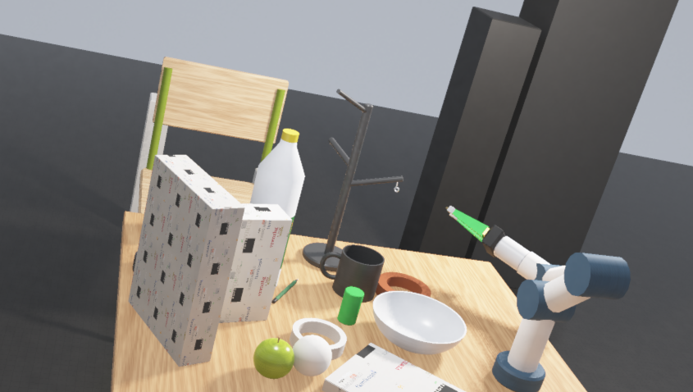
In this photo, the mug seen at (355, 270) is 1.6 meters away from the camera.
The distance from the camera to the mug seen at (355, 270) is 1.6 meters.
